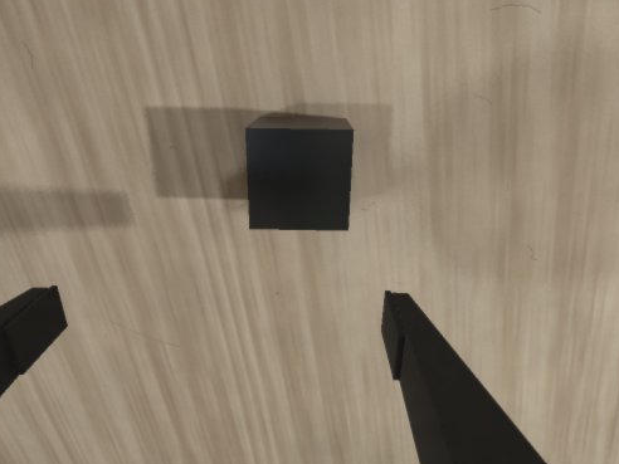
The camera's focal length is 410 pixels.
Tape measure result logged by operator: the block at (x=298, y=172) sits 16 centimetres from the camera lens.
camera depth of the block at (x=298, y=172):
16 centimetres
